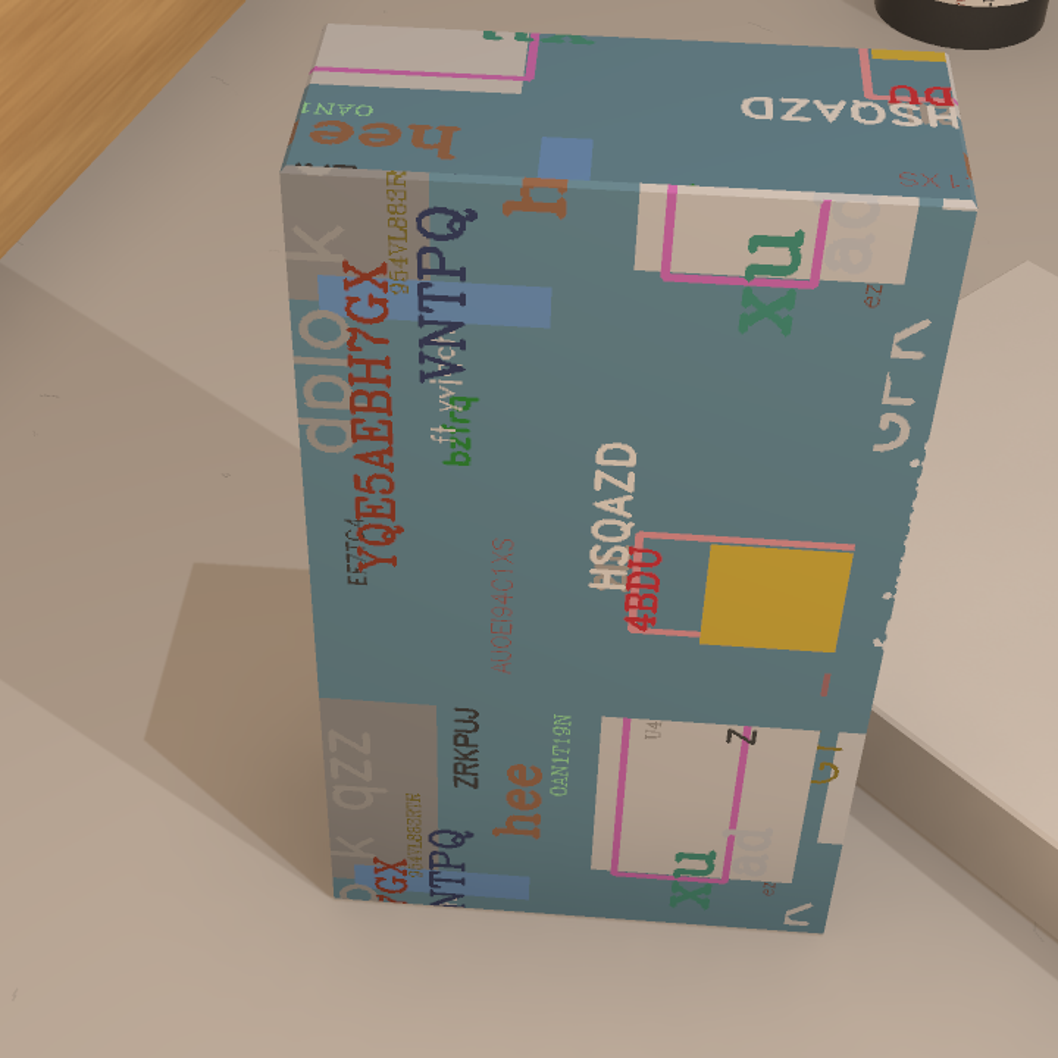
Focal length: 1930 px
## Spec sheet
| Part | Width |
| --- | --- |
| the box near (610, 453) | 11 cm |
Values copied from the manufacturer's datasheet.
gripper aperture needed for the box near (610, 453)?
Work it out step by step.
Actual span ≈ 11.0 cm (given)
No estimate is needed, so the answer is 11.0 cm.
